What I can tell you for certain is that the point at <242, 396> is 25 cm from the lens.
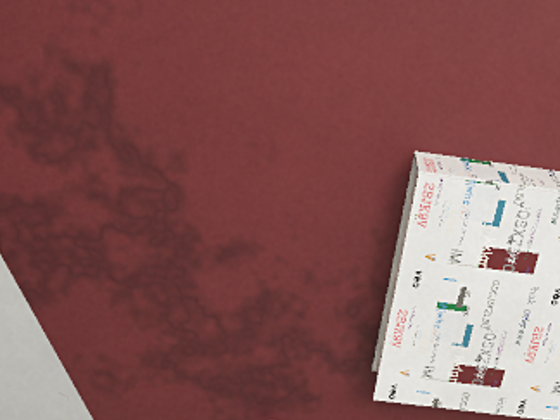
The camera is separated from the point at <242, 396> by 25 cm.
